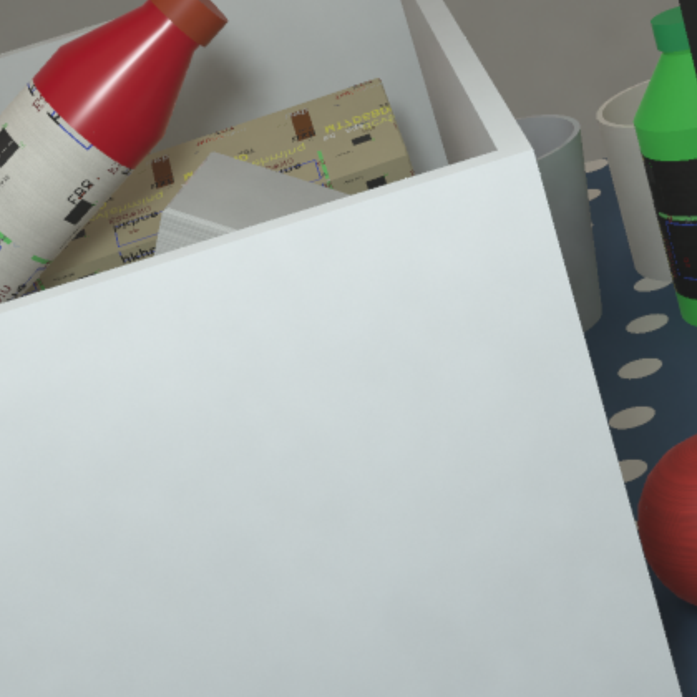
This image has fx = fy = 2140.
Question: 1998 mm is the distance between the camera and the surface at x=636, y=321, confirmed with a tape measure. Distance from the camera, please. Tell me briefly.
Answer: Relative to the camera, the surface at x=636, y=321 sits at a depth of 1998 mm.

